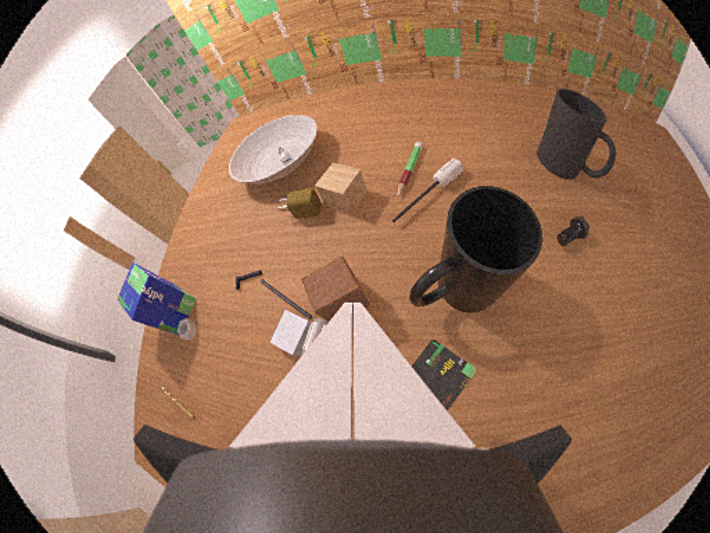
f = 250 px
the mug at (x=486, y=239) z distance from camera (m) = 0.219
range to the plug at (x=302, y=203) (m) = 0.289
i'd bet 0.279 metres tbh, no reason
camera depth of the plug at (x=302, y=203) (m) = 0.289
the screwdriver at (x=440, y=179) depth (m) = 0.277
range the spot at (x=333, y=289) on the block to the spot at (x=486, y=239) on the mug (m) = 0.151
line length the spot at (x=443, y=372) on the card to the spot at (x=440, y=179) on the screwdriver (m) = 0.213
